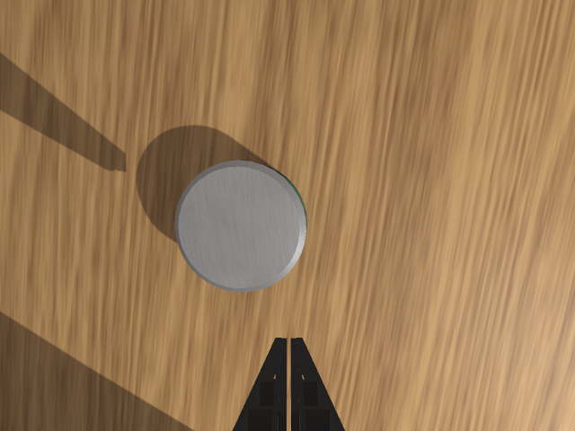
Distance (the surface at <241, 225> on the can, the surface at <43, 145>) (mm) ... 170
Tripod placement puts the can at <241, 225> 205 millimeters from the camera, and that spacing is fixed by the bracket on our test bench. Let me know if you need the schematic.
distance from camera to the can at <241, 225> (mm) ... 205
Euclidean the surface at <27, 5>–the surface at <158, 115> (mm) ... 122
